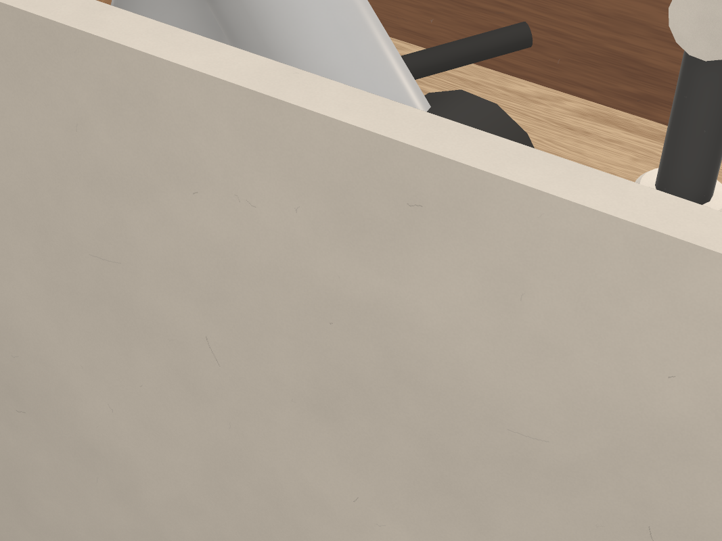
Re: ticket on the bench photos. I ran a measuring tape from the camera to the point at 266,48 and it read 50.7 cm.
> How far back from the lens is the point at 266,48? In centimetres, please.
The camera is 50.7 cm from the point at 266,48.
